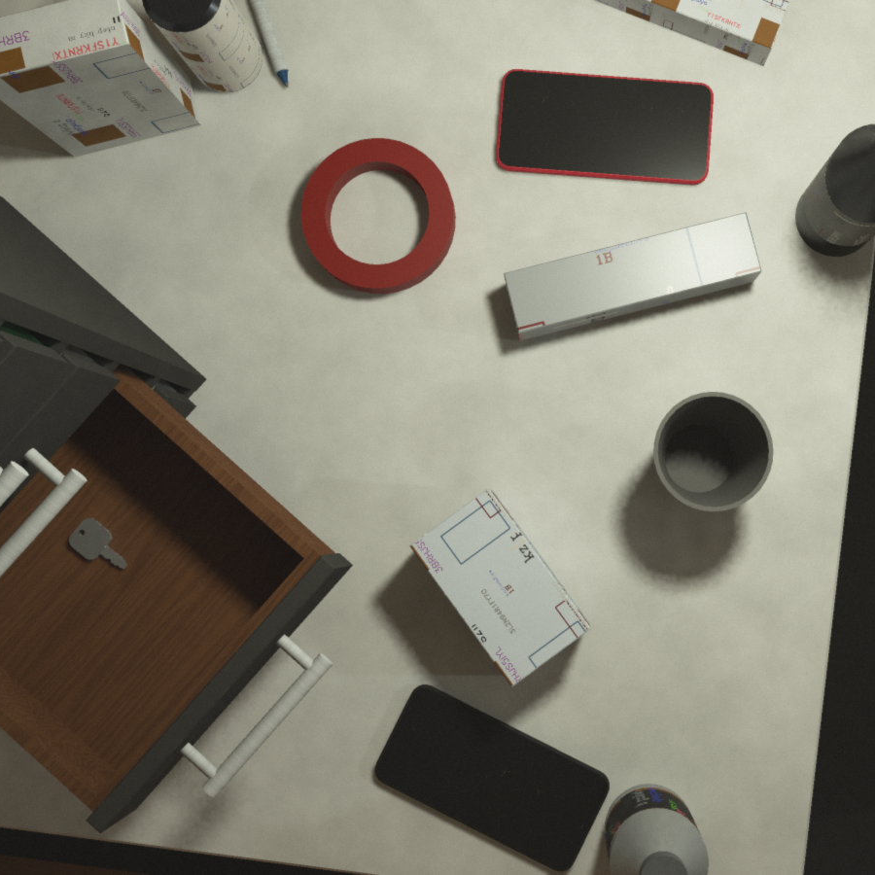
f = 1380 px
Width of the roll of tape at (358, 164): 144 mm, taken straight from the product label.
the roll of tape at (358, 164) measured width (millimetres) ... 144
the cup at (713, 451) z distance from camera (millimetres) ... 1332
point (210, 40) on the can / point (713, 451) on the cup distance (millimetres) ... 595
